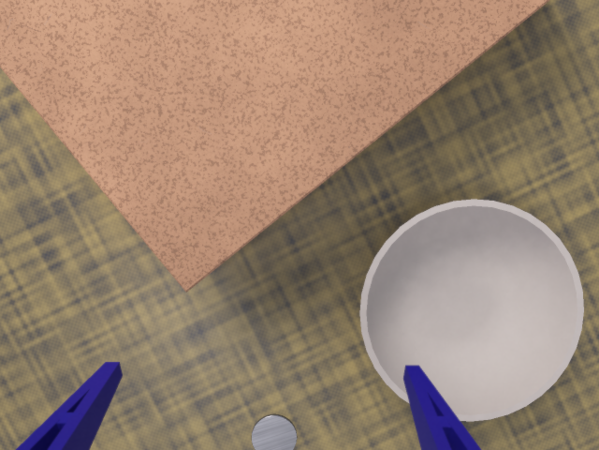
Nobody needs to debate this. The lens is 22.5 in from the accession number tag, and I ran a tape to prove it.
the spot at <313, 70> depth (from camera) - 6.4 in
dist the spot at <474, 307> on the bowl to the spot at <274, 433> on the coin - 4.9 in
